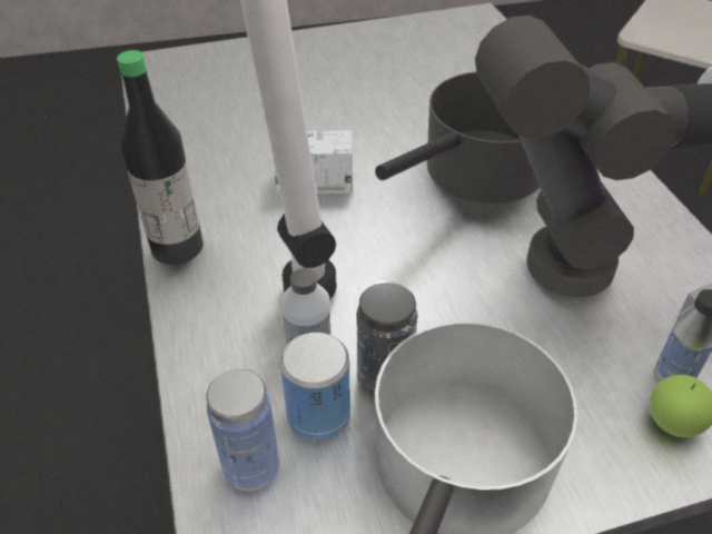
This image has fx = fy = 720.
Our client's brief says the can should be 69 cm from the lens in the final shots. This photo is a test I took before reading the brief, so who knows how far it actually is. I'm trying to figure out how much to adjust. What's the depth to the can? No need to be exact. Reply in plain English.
Approximately 74 cm.

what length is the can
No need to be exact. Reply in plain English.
Roughly 12 cm at its longest.

